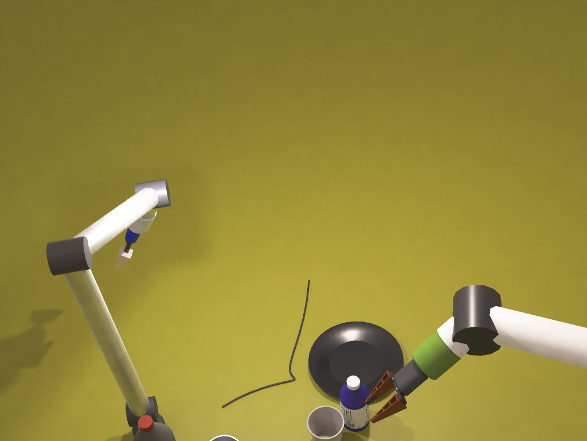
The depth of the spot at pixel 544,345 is 148 cm.
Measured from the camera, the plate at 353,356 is 212 cm away.
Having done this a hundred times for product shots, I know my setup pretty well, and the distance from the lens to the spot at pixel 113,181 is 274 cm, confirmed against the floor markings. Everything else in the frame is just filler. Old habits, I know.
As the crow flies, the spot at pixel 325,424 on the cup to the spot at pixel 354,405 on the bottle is 12 cm.
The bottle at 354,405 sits 194 cm from the camera.
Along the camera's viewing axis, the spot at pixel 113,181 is 274 cm out.
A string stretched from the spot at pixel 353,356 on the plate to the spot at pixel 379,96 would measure 110 cm.
